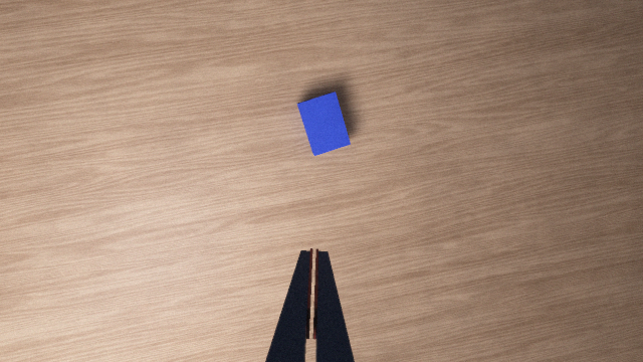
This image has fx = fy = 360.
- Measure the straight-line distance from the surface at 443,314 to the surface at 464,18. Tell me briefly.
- ~311 mm
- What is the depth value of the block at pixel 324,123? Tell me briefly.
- I'd estimate 328 mm.
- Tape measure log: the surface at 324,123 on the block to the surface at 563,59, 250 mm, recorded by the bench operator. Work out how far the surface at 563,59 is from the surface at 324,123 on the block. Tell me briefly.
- I get 250 mm.
